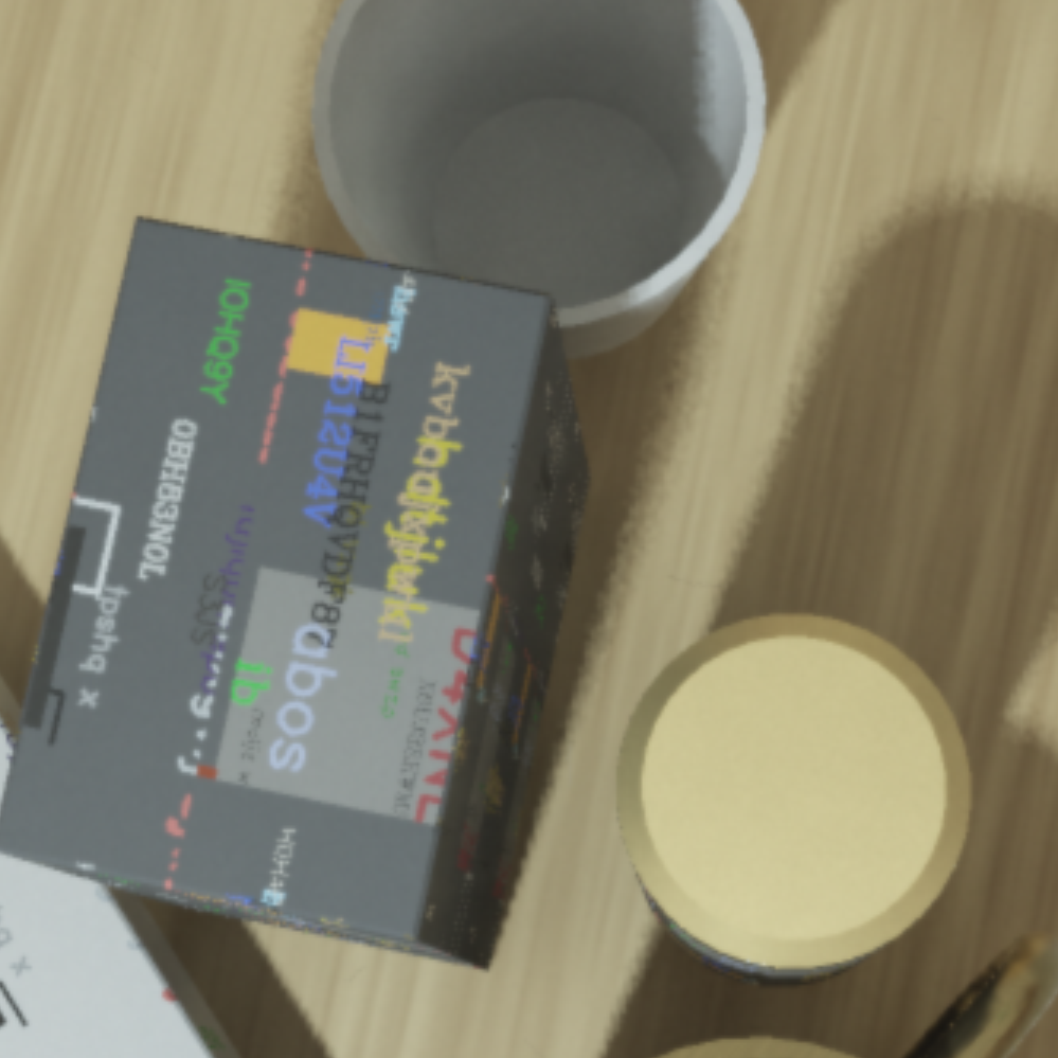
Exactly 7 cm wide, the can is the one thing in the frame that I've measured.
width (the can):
7 cm
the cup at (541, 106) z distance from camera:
88 cm
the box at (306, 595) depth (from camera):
65 cm
